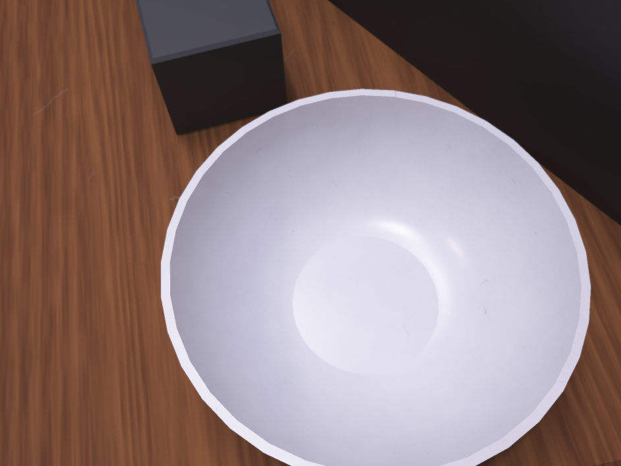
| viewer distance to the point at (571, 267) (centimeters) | 21 |
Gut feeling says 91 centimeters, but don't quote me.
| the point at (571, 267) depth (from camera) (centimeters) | 21 |
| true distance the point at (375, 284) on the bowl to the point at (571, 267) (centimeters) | 7 |
